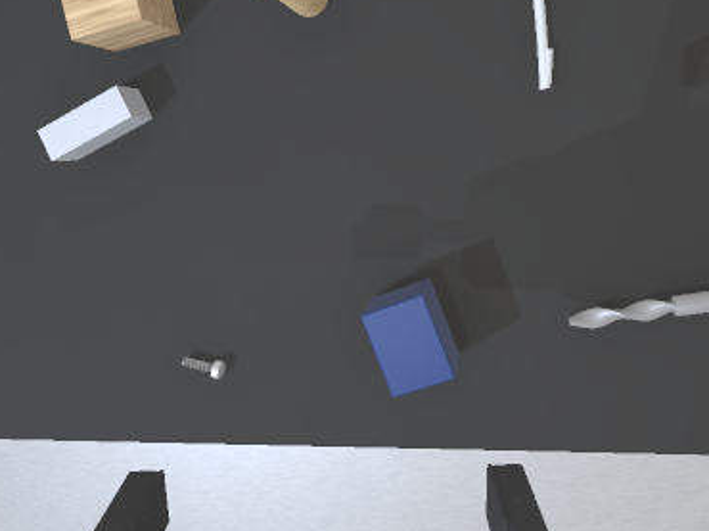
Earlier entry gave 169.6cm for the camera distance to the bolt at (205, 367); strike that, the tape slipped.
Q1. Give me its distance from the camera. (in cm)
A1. approx. 41.1 centimetres

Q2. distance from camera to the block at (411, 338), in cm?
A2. approx. 34.2 centimetres

